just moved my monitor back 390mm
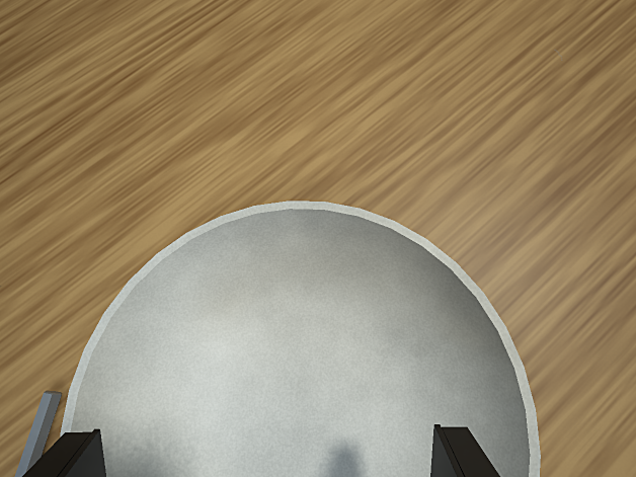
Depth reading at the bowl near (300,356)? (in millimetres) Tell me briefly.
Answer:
Roughly 158mm.
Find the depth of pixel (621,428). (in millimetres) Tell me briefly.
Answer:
151mm from the camera.
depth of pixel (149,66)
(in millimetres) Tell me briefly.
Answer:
Roughly 205mm.
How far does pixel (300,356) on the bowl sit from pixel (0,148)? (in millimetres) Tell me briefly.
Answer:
Close to 170mm.
